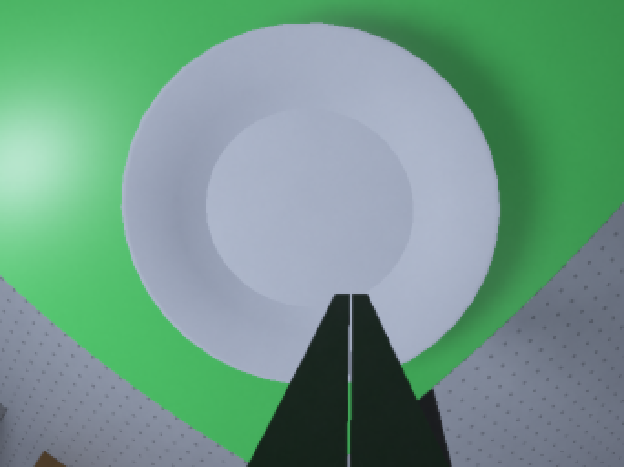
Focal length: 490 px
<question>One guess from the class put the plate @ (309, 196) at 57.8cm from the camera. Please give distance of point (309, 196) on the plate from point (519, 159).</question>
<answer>roughly 12.6cm</answer>
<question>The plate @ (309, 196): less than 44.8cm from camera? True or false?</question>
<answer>true</answer>
